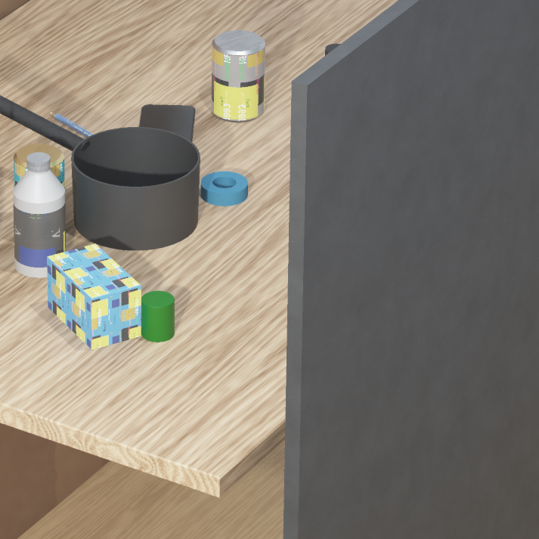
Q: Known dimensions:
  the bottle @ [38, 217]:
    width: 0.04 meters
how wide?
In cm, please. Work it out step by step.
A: Actual span = 4.0 cm (given)
No estimate is needed, so the answer is 4.0 cm.
